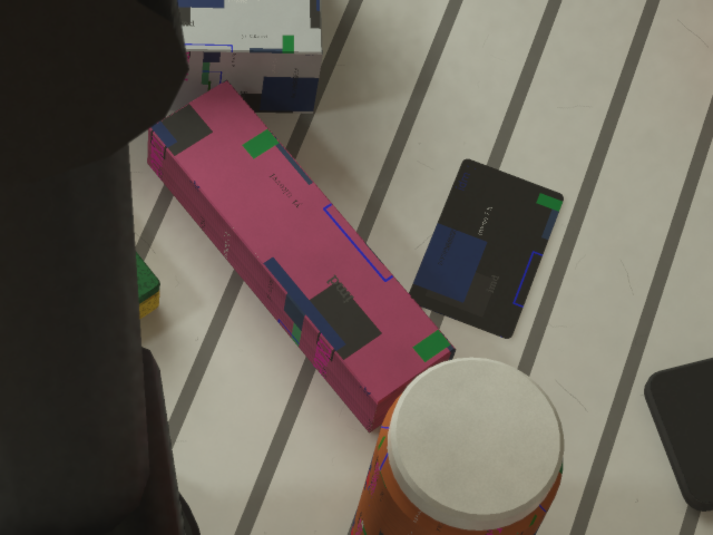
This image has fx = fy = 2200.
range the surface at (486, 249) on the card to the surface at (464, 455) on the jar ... 22 cm
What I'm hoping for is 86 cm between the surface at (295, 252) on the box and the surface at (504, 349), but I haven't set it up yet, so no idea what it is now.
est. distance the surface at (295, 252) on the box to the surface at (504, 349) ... 11 cm
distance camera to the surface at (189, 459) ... 101 cm
